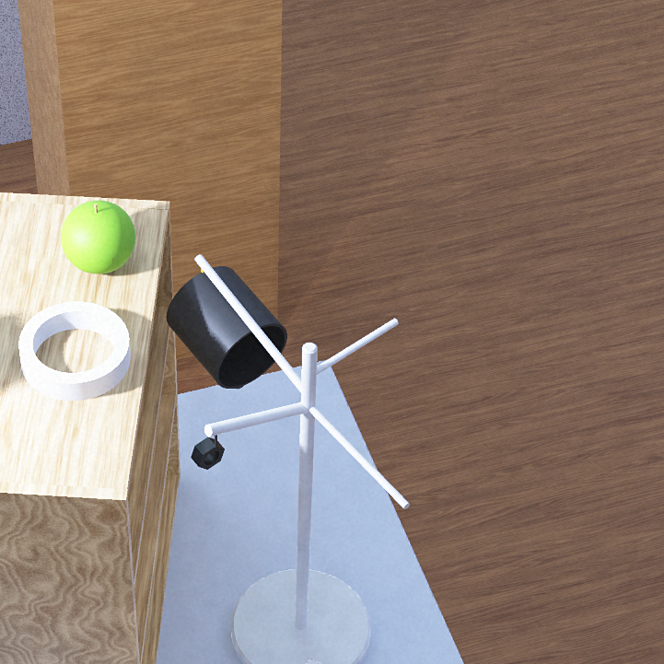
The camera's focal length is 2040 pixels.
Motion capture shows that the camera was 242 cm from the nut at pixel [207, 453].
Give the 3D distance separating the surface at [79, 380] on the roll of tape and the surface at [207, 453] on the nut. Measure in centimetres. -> 18
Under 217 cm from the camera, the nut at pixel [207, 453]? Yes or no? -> No
